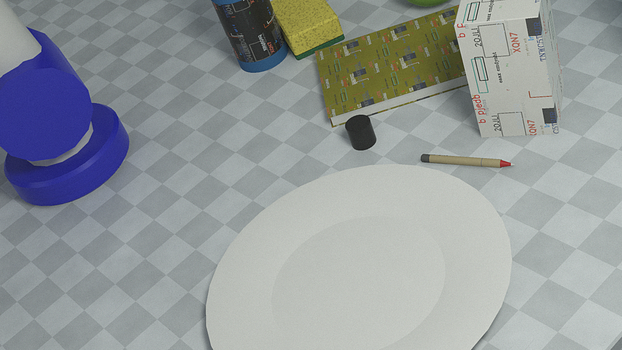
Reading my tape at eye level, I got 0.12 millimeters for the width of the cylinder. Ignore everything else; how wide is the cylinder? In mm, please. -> It looks closer to 24 millimeters, so I'd double-check that 0.12 millimeters.
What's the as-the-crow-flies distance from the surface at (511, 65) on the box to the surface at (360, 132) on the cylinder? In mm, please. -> 162 millimeters
